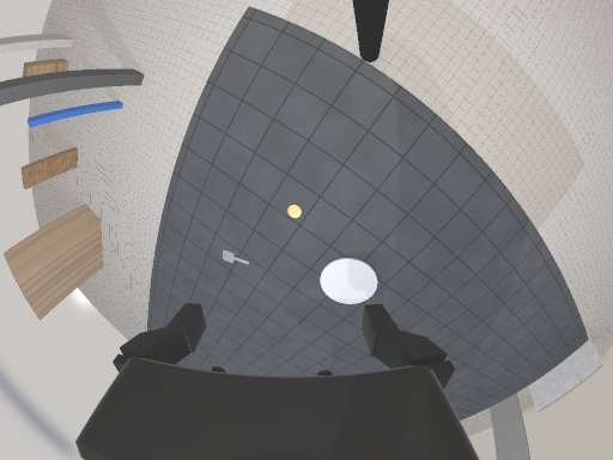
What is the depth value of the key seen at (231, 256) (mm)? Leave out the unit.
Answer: 412
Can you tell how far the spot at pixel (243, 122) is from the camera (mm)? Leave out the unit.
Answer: 305
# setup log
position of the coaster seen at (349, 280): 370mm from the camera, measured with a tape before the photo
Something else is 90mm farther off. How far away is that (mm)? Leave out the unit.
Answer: 460
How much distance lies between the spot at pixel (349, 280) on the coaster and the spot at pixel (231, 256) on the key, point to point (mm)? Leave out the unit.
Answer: 203
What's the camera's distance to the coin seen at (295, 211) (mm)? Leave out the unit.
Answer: 341
